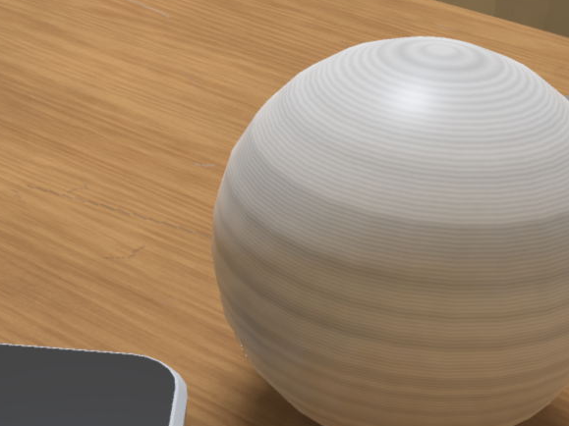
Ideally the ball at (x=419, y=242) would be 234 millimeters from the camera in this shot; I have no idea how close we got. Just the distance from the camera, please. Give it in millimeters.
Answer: about 178 millimeters
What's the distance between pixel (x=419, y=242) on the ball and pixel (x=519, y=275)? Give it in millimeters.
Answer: about 15 millimeters
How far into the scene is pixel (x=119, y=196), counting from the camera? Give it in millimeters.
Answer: about 287 millimeters
